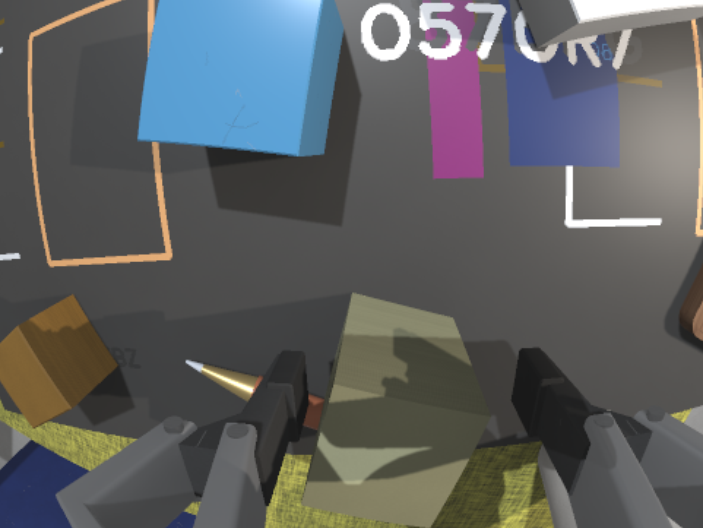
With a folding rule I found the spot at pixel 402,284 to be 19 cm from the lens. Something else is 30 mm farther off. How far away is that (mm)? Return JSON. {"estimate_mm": 220}
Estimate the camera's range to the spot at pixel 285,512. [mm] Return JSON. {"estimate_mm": 242}
